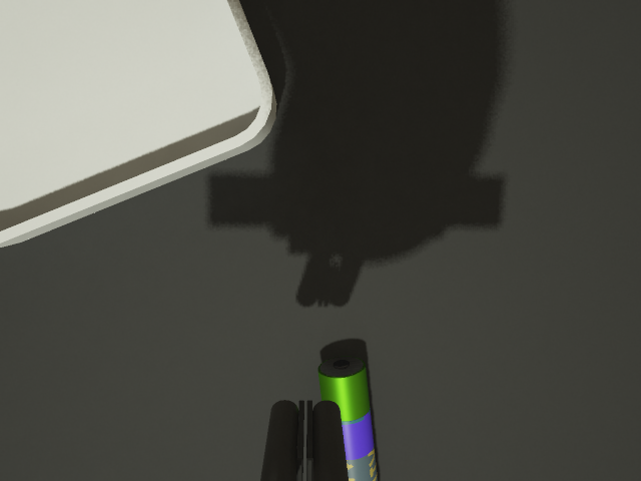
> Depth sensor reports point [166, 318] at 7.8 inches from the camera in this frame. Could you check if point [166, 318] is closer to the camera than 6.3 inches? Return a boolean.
false
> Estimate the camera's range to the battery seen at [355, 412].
roughly 7.4 inches
